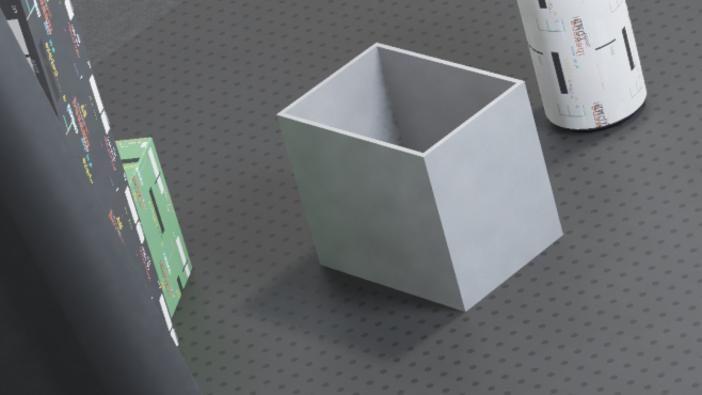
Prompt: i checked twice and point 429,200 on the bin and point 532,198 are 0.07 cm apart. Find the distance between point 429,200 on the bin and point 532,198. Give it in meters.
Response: Roughly 0.07 meters. The 0.07 cm figure must have the wrong number or unit.

